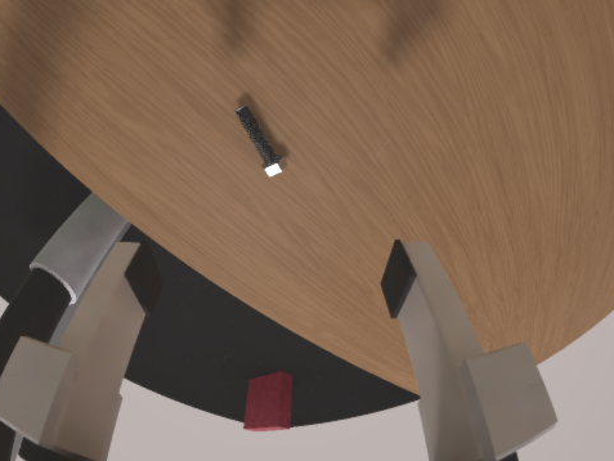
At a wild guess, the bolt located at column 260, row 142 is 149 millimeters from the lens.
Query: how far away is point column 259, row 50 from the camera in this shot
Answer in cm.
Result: 14.1
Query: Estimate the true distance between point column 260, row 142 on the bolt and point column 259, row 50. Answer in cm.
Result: 6
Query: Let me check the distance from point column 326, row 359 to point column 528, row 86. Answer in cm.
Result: 248.3
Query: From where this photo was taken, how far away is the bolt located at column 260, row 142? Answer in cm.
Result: 16.9
